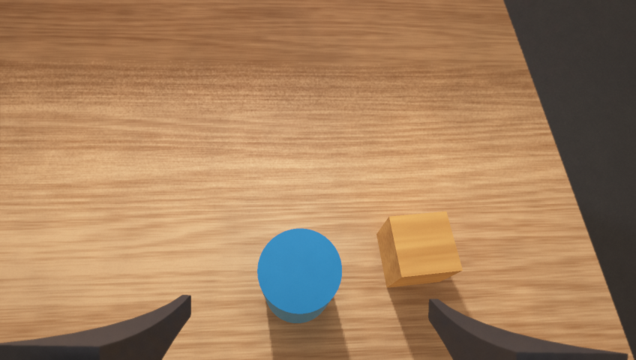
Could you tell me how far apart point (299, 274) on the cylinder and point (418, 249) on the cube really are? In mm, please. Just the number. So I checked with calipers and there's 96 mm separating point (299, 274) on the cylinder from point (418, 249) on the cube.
96
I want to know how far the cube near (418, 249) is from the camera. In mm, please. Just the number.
279
